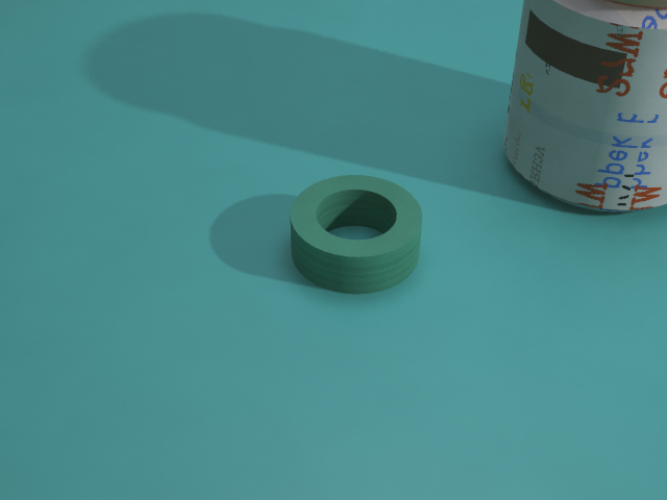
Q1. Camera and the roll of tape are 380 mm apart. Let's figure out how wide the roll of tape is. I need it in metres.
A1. 0.05

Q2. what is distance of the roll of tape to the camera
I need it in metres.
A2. 0.38

